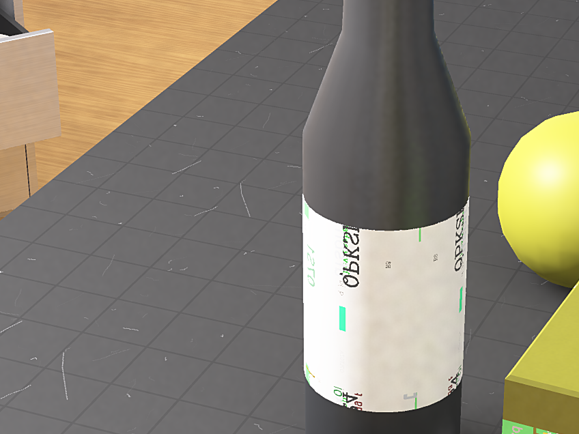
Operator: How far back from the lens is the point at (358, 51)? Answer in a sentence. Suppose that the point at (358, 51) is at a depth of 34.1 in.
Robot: I'll go with the given 34.1 in.
